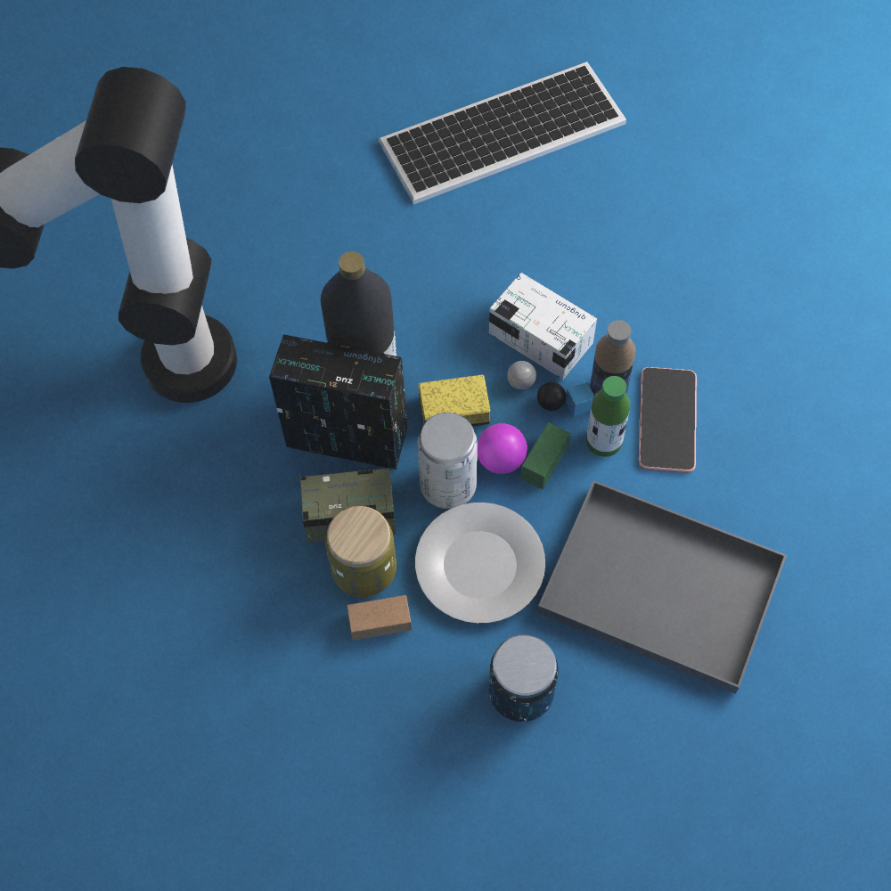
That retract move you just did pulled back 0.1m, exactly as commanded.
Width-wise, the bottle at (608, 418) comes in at 0.05m.
